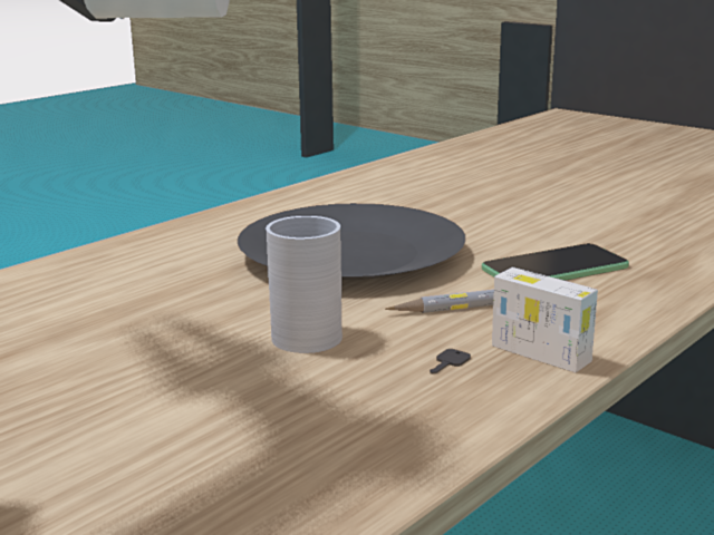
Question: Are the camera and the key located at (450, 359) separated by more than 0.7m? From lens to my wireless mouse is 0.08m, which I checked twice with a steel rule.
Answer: Yes.

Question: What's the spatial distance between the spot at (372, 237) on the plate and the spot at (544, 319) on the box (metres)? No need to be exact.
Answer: 0.36

